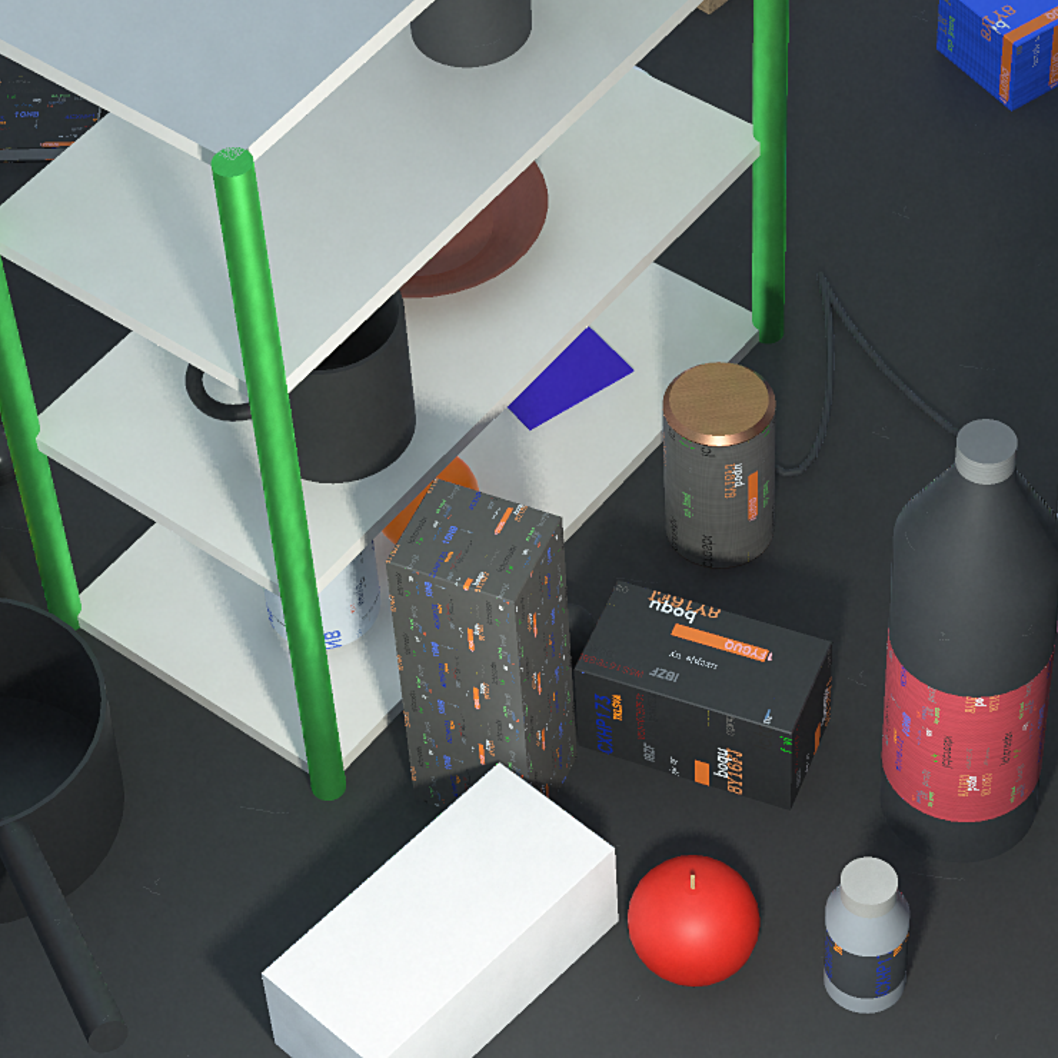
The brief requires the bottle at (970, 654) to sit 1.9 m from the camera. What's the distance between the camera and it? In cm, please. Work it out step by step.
Actual size ≈ 8.6 cm
Endpoints: (889, 636), (1054, 645)
Apparent size = √((1054 - 889)² + (645 - 636)²) = 165 px
Focal length ≈ 3410 px
Distance = focal length × actual size / apparent size = 3410 × 8.6 / 165 = 177.7 cm
